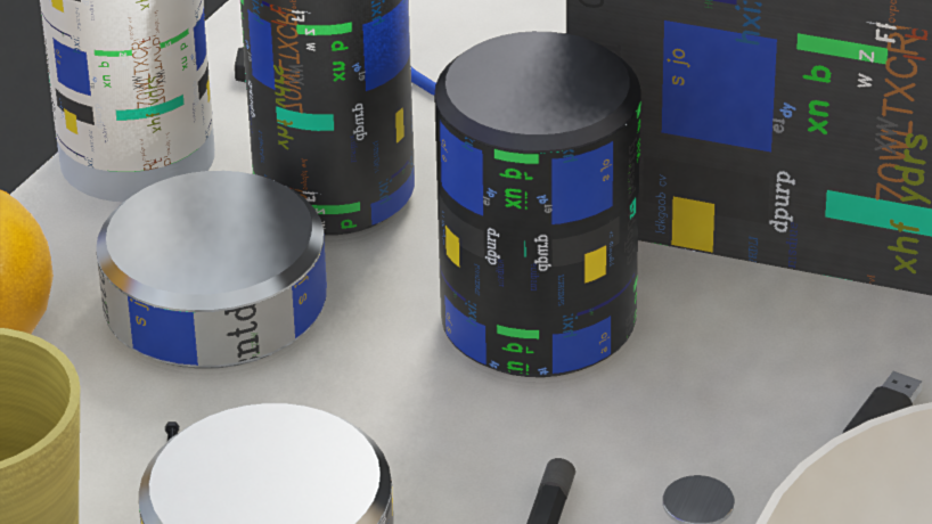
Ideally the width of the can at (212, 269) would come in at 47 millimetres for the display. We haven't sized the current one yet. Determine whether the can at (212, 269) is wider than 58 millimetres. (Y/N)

Y

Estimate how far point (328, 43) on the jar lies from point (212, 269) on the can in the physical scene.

95 millimetres

